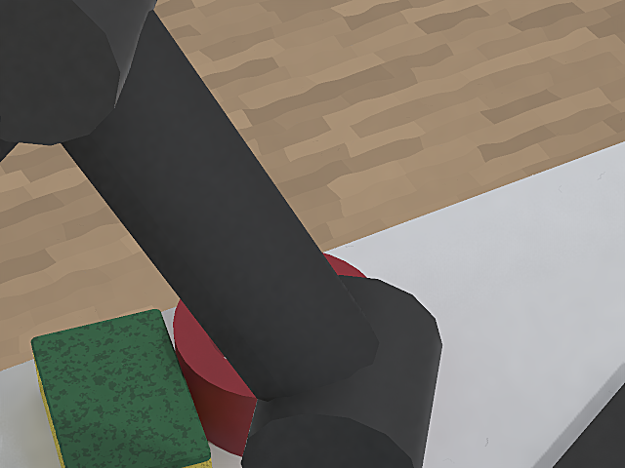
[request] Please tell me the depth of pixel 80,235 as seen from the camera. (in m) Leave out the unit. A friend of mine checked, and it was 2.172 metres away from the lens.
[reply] 2.172
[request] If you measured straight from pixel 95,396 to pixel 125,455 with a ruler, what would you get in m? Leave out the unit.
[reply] 0.043
